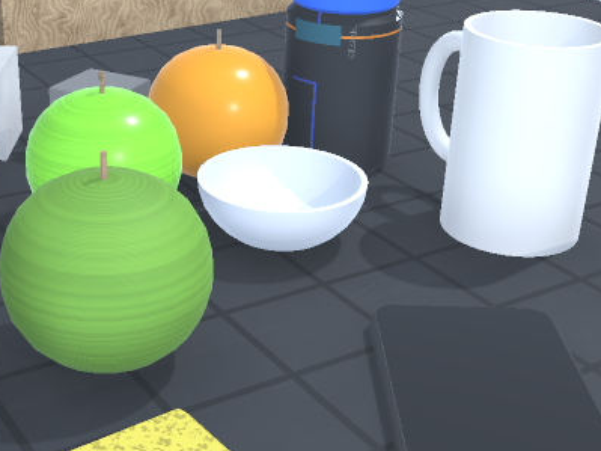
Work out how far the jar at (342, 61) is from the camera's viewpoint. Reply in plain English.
Roughly 53.9 cm.
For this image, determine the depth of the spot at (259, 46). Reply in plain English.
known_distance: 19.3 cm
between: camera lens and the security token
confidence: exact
Somewhere near 79.9 cm.
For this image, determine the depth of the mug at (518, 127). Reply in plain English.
Looks like 47.2 cm.
